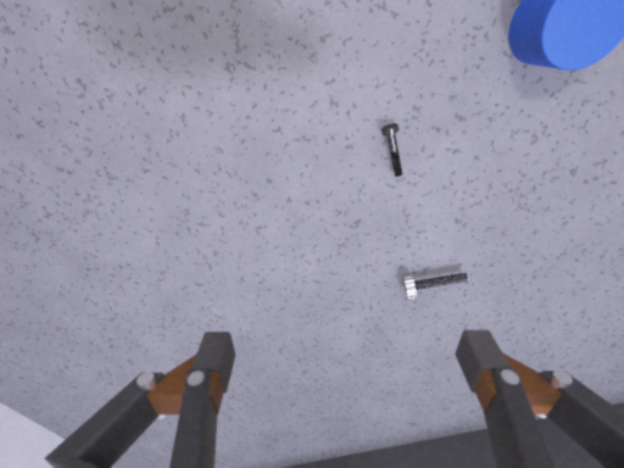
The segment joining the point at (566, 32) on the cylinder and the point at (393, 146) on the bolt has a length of 13 centimetres.
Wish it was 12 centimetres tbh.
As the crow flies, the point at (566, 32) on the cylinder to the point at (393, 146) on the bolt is 13 centimetres.
